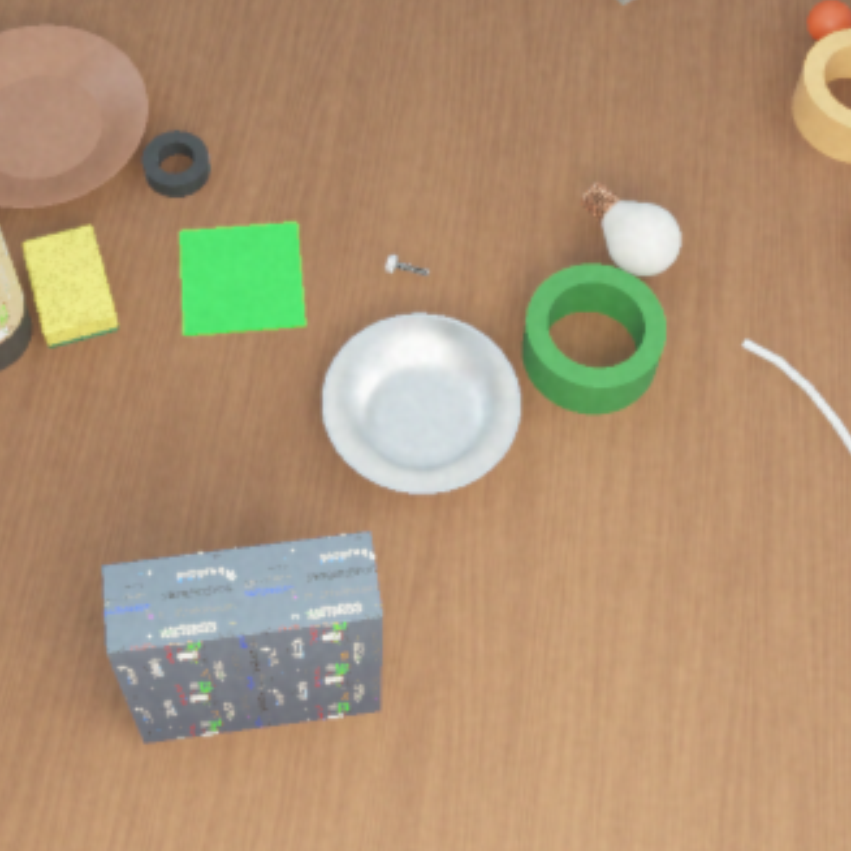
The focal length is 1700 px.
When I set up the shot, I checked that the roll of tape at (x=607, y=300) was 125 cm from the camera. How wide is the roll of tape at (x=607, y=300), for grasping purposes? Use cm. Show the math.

Depth ≈ 125.0 cm (your figure)
Endpoints: (524, 339), (664, 339)
Apparent span = 664 - 524 = 140 px
Physical span = depth * apparent span / focal length = 125.0 * 140 / 1700 = 10.3 cm
